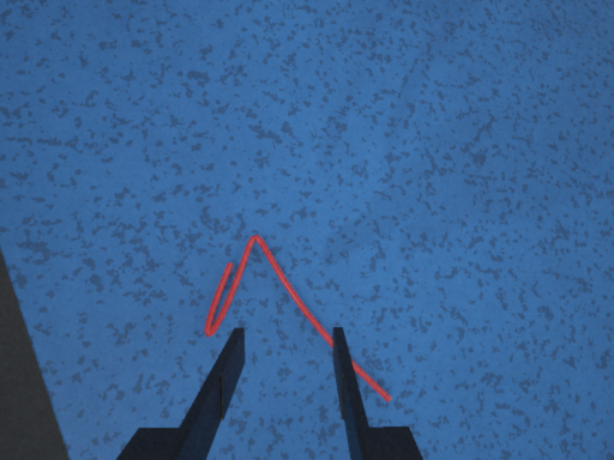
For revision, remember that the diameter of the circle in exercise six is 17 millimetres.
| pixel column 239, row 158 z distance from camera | 271 millimetres |
